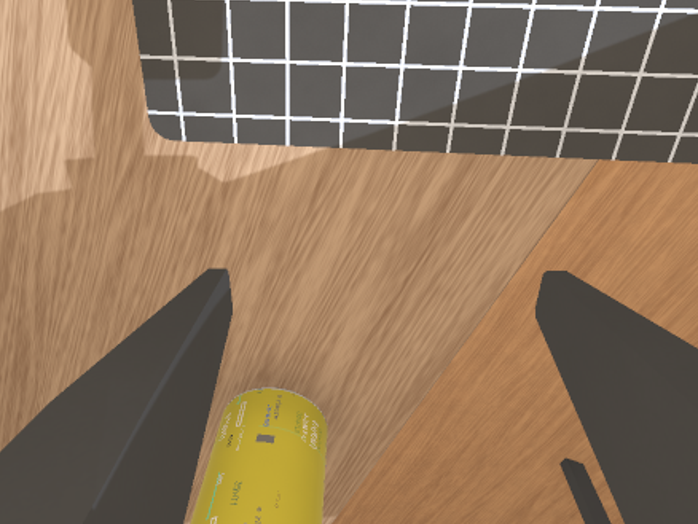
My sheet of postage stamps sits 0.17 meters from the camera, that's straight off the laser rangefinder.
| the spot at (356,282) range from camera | 0.283 meters |
